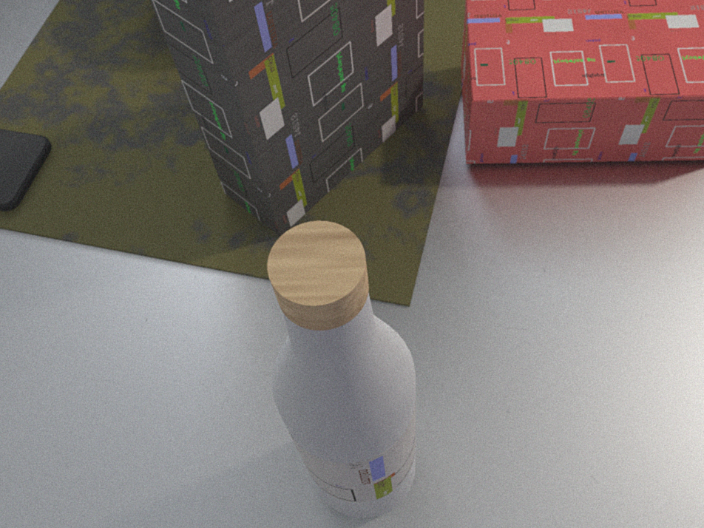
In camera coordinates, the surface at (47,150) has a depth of 21.6 inches.
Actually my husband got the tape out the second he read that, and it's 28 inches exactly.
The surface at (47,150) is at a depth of 28 inches.
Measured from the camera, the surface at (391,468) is 16.8 inches away.
